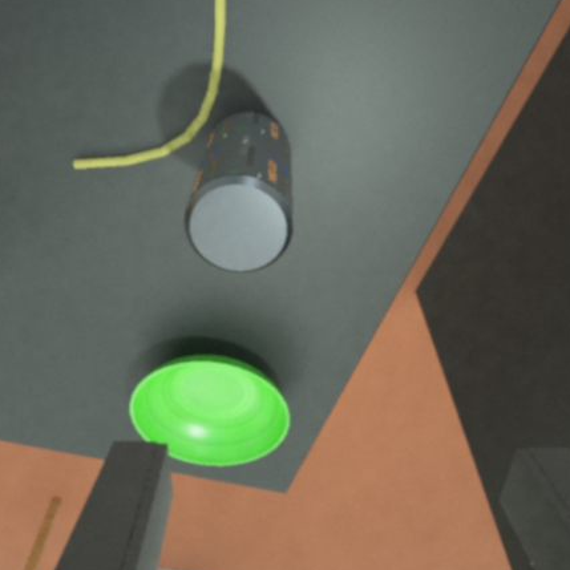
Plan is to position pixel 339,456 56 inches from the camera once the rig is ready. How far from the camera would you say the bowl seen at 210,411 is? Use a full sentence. The bowl seen at 210,411 has a depth from the camera of 22.5 inches.
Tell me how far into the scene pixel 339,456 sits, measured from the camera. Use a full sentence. Pixel 339,456 is at a depth of 65.3 inches.
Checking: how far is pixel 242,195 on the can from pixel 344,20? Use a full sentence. Going straight from pixel 242,195 on the can to pixel 344,20 covers 6 inches.
